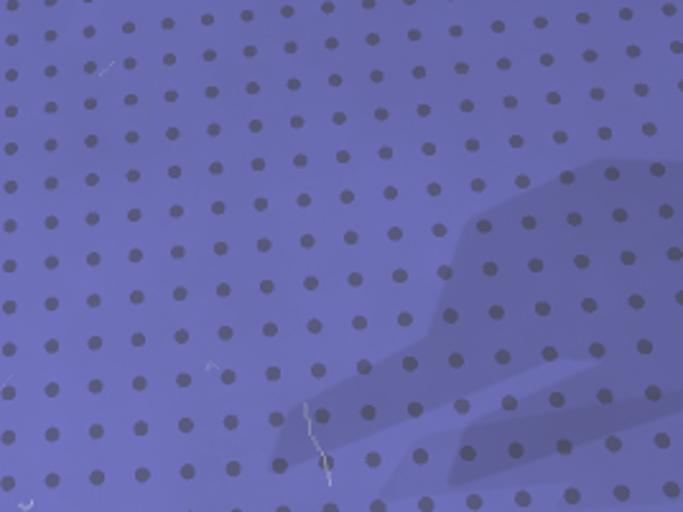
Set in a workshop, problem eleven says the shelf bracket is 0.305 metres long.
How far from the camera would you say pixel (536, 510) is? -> 0.223 metres.
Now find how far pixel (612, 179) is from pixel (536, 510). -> 0.103 metres.
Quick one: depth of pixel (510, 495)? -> 0.224 metres.
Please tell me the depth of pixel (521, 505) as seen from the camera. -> 0.223 metres.
